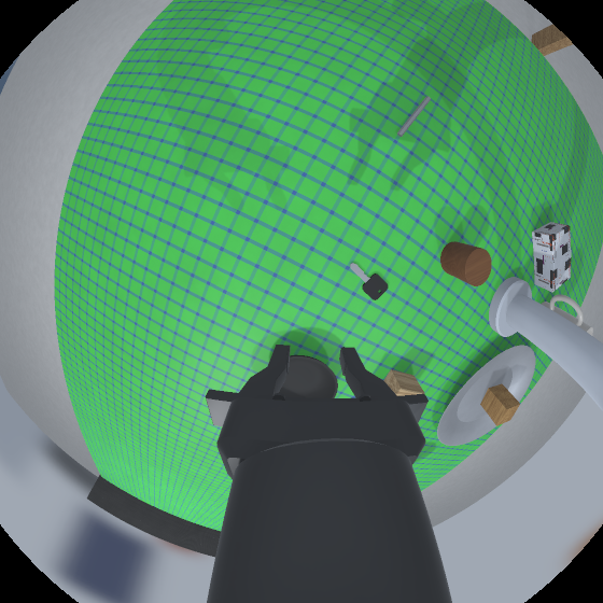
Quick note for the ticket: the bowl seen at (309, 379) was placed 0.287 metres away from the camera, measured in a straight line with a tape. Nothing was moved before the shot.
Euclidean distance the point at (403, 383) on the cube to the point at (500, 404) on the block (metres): 0.225
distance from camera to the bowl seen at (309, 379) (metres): 0.287
